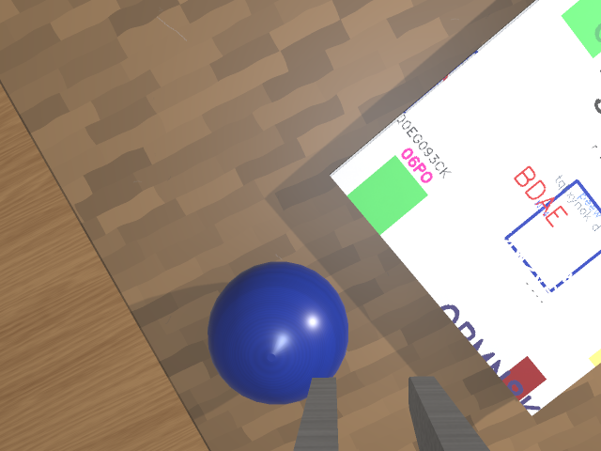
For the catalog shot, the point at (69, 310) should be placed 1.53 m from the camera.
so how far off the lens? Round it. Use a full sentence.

The distance between the lens and the point at (69, 310) is 1.11 m.

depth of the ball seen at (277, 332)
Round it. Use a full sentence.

The ball seen at (277, 332) is at a depth of 0.22 m.

